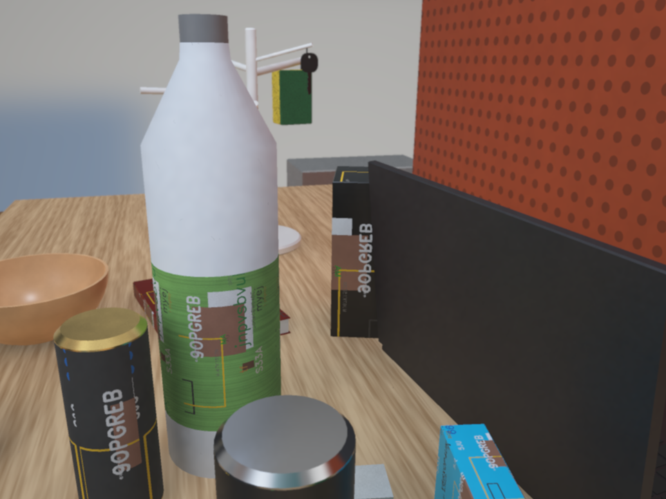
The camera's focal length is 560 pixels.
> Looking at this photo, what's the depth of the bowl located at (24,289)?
65.6 centimetres.
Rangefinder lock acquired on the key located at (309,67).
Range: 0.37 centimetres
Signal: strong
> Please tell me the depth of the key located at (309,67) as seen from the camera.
It looks closer to 81.5 centimetres, so I'd double-check that 0.37 centimetres.
